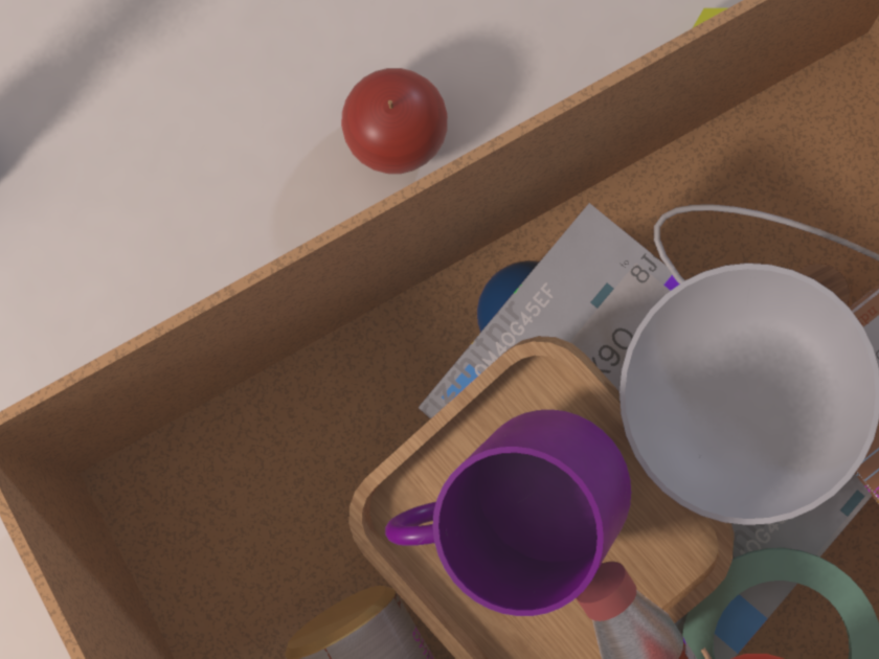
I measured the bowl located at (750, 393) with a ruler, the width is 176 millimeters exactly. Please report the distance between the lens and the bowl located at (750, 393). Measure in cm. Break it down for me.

Physical size = 17.6 cm (your figure)
Edge pixels: (658, 302), (841, 485)
Size in pixels = √((841 − 658)² + (485 − 302)²) = 259 px
Focal length ≈ 1700 px
Distance from the camera = focal length × physical size / size in pixels = 1700 × 17.6 / 259 = 115.5 cm
